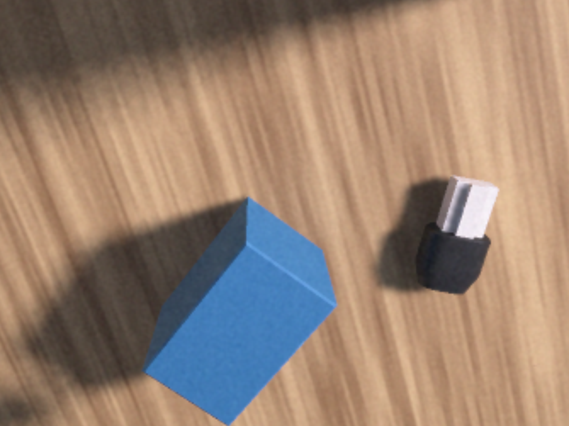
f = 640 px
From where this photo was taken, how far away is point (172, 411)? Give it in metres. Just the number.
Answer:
0.213
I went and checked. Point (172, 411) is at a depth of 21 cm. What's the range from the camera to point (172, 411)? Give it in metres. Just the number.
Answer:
0.21
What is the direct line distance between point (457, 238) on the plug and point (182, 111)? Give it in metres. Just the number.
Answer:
0.084
